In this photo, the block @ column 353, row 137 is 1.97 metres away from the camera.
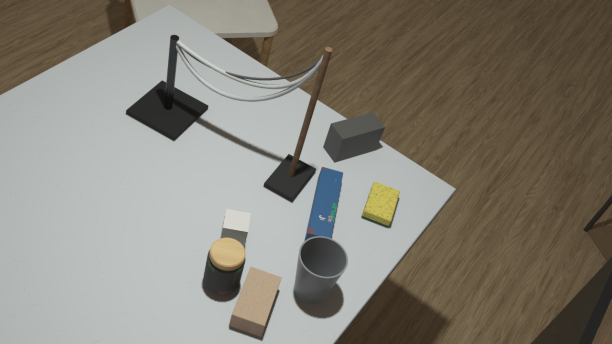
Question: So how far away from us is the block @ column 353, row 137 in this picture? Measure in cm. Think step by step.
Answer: Distance from the camera = 197.0 cm (from the question)
There's nothing to calculate: the depth is 197.0 cm.
